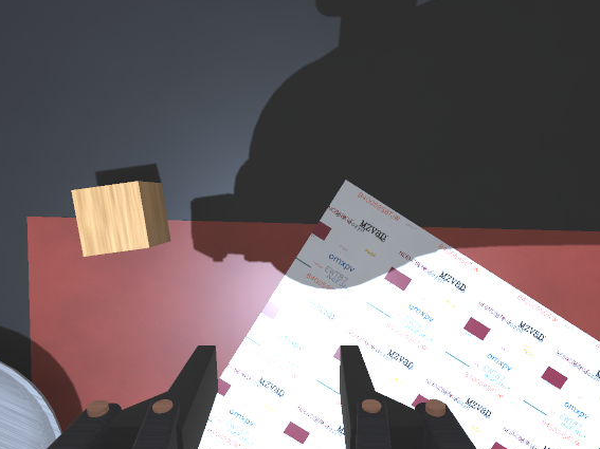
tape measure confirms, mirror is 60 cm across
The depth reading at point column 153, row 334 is 25 cm.
